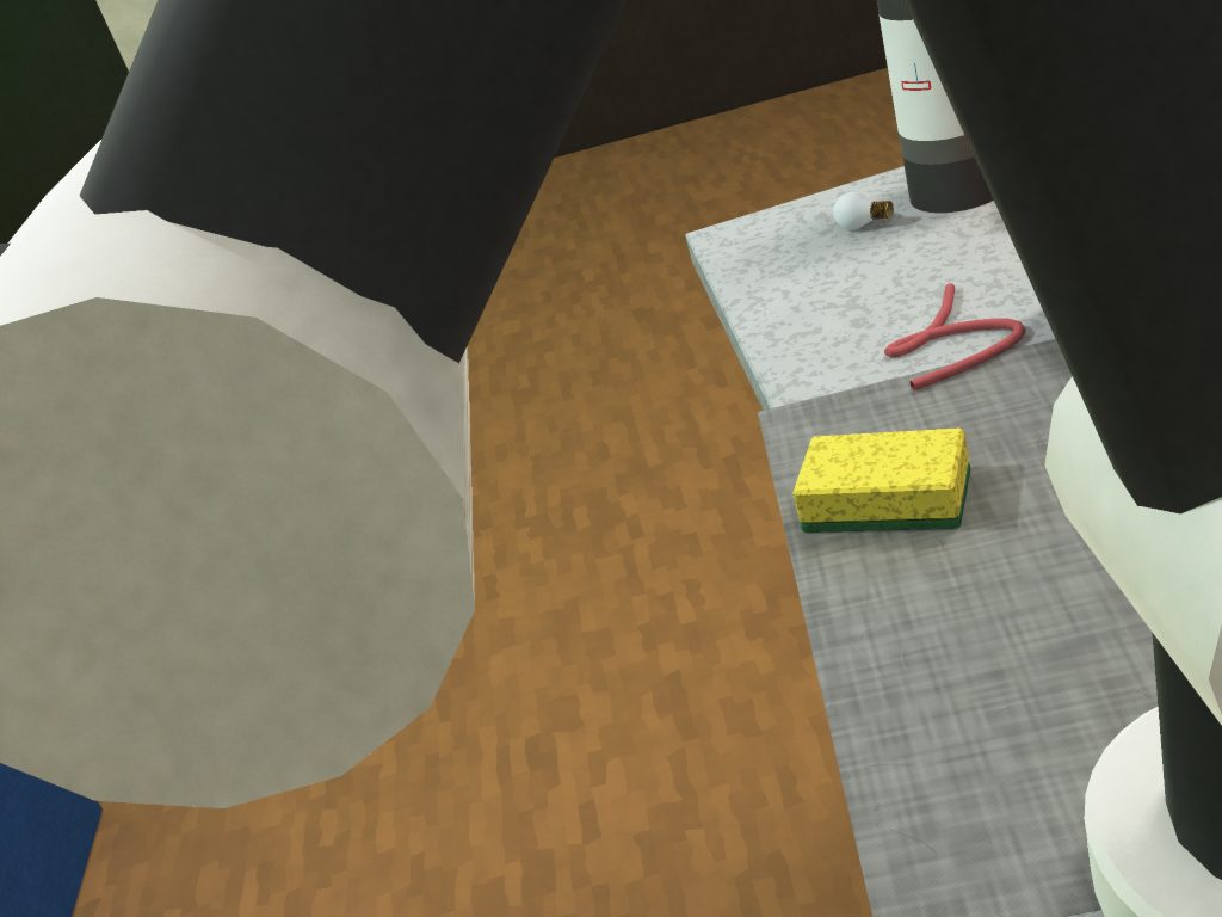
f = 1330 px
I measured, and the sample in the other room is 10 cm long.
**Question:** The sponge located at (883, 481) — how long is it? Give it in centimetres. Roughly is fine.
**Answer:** 9

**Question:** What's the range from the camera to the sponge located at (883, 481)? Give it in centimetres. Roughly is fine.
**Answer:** 70

